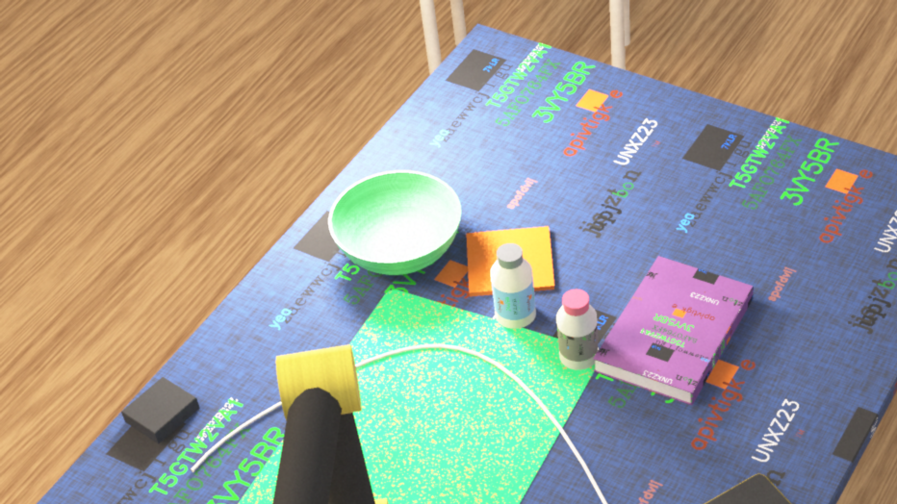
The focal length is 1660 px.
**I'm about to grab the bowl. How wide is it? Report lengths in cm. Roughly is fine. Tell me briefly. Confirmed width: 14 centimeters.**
You said it's 14 centimeters.

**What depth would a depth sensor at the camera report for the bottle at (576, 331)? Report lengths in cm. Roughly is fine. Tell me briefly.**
167 centimeters.

